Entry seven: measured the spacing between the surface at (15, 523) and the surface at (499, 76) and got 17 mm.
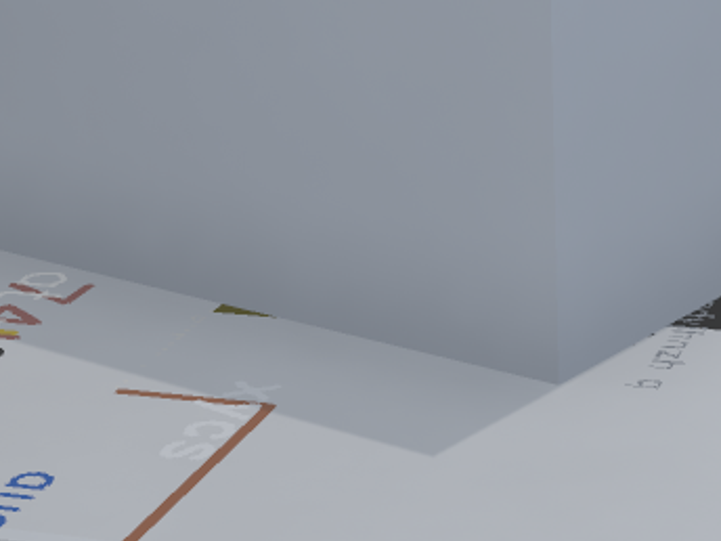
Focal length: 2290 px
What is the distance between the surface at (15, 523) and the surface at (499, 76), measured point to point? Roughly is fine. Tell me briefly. I think there's been a mix-up: it looks like 17 centimeters, not 17 mm.
